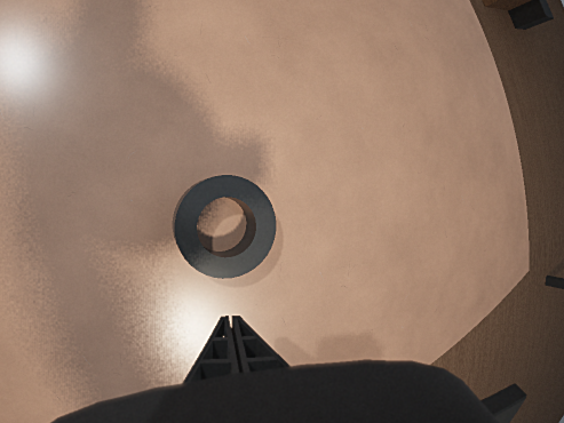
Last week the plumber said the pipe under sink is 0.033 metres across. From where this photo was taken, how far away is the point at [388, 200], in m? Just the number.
0.233
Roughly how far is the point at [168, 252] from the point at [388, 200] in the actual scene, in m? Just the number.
0.157
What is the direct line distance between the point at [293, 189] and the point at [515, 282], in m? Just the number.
0.326
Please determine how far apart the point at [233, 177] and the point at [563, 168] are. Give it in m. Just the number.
2.743
